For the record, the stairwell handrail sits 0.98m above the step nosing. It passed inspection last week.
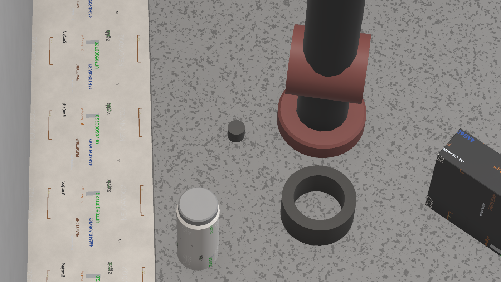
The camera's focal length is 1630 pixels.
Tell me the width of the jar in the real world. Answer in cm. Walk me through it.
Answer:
Depth ≈ 229.6 cm
Edges: (176, 228), (218, 228)
Size in pixels = 218 − 176 = 42 px
Real size = depth × size in pixels / focal length = 229.6 × 42 / 1630 = 5.9 cm
